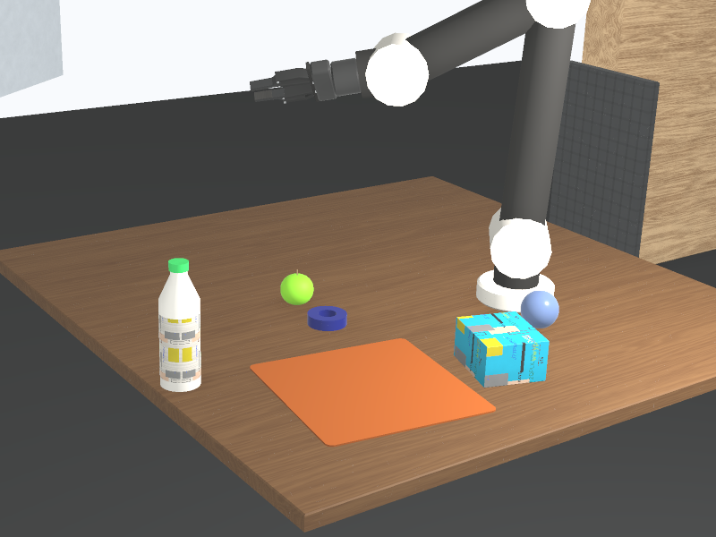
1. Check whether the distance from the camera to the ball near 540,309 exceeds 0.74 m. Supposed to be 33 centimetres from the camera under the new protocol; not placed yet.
yep
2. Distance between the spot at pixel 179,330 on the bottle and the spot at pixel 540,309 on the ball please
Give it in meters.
0.64 m
